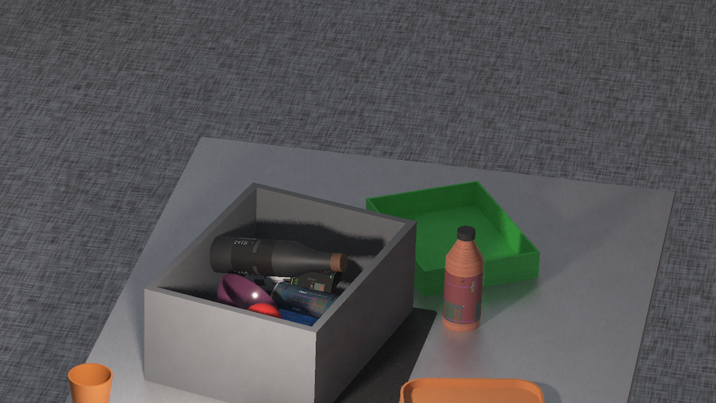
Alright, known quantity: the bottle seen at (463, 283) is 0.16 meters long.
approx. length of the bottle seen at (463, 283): 0.16 meters
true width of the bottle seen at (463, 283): 0.05 meters
